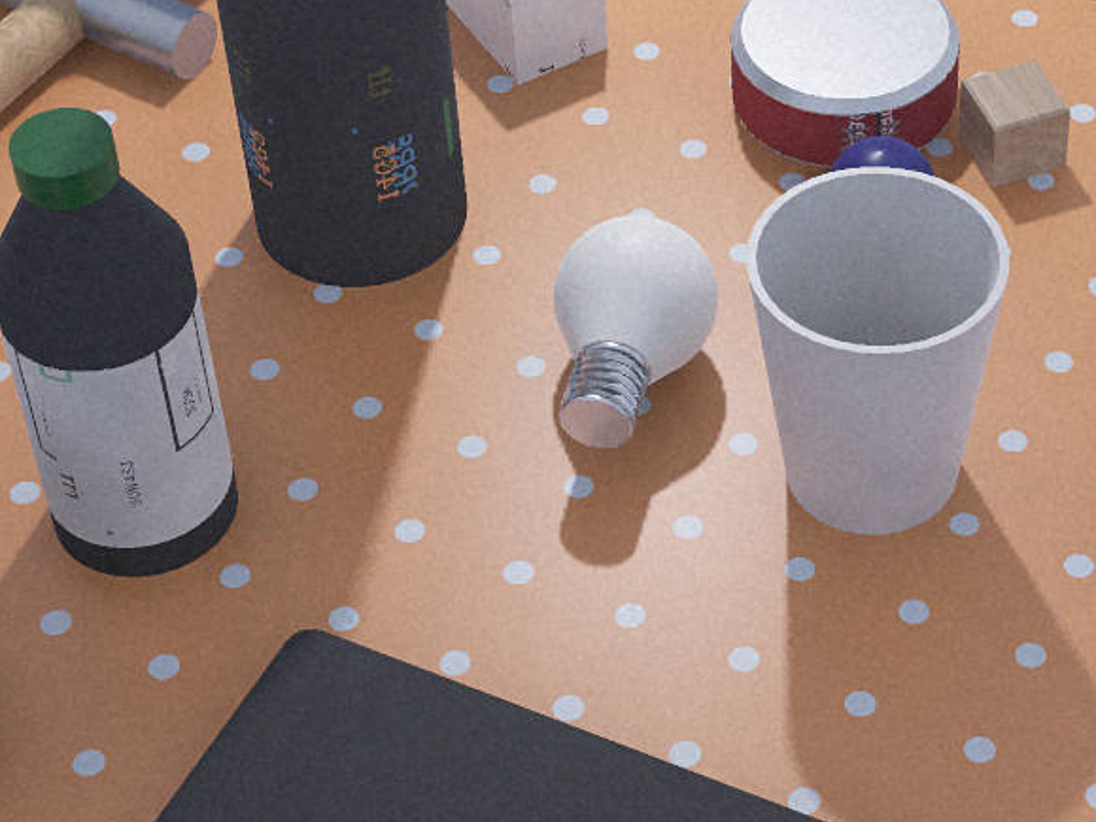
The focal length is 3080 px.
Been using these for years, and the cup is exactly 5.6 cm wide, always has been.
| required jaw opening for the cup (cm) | 5.6 |
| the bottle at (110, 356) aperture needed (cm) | 4.5 |
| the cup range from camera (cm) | 77.9 |
